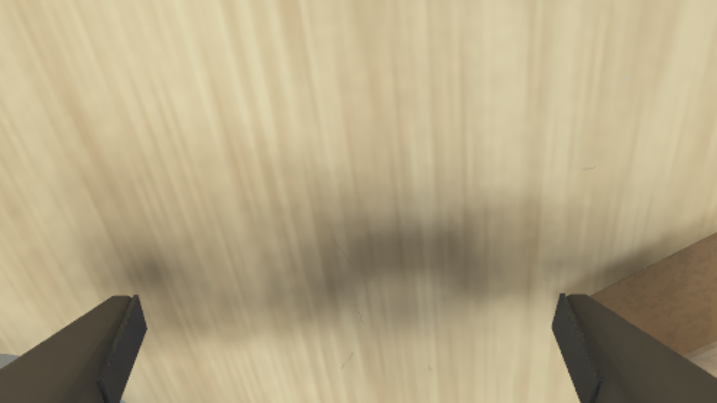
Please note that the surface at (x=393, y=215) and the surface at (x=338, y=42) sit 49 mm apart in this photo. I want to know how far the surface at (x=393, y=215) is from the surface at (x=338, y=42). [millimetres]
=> That's given as 49 mm.
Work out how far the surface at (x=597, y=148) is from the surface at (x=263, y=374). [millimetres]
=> It comes to 121 mm.
